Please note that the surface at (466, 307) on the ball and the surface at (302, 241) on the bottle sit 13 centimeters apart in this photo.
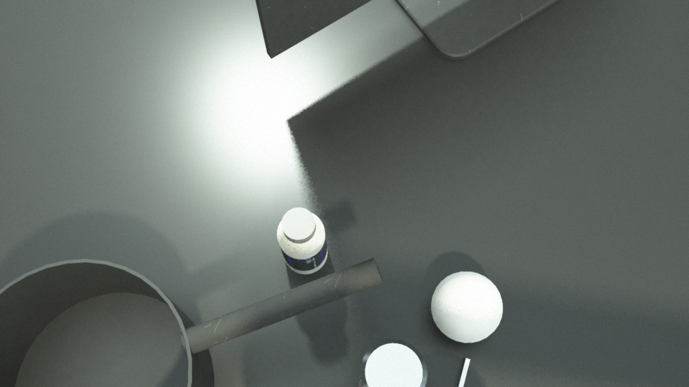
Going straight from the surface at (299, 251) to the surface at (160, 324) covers 13.7 centimeters.
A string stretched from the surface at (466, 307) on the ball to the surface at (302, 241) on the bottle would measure 13 centimeters.
